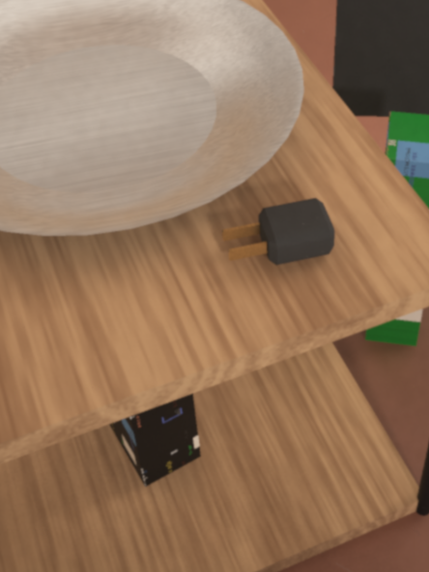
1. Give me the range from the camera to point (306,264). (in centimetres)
41.8 cm
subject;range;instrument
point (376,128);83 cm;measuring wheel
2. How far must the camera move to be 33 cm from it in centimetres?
50 cm
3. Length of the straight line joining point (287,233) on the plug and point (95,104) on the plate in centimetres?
15.4 cm
